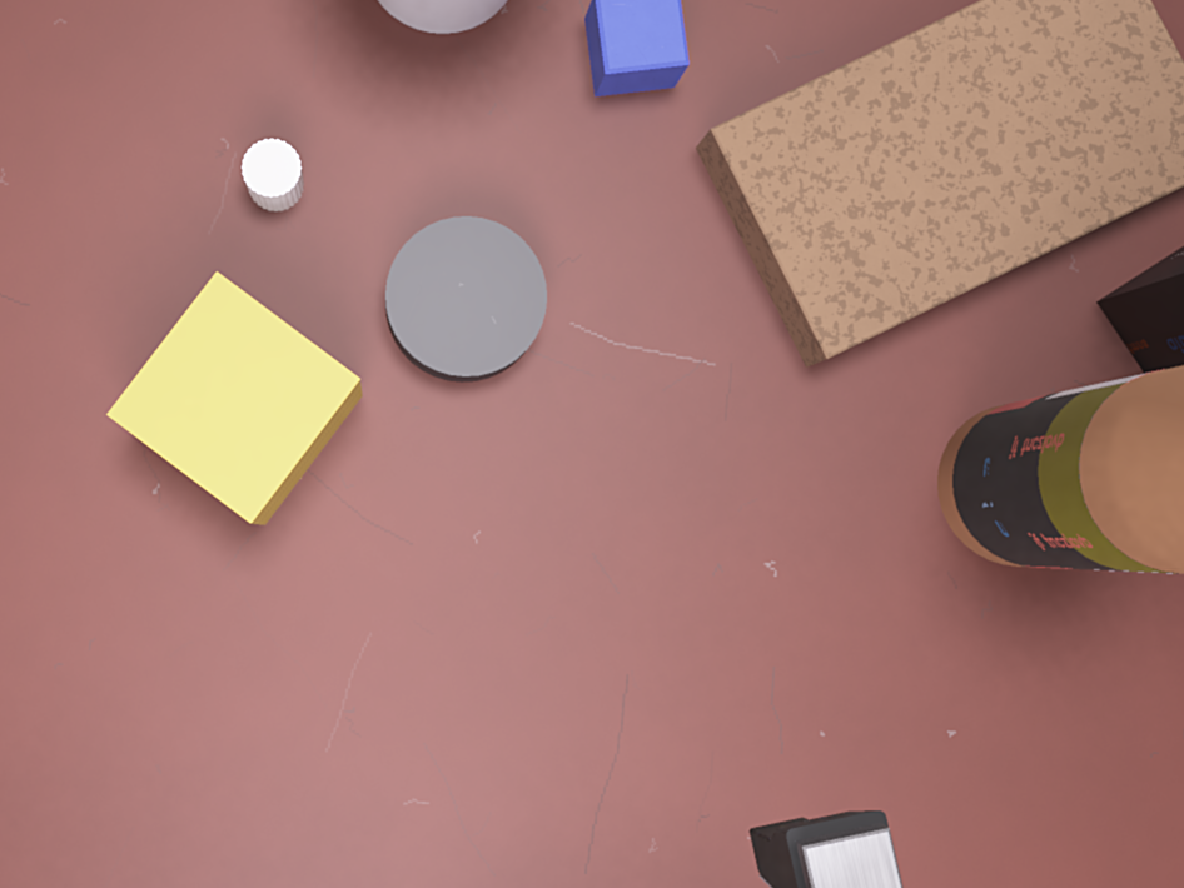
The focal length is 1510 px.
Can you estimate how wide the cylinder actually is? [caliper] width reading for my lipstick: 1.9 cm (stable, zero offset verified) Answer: around 5.7 cm
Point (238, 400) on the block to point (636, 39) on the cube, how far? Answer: around 19.2 cm
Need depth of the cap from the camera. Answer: around 53.6 cm
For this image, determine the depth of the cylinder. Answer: around 53.7 cm
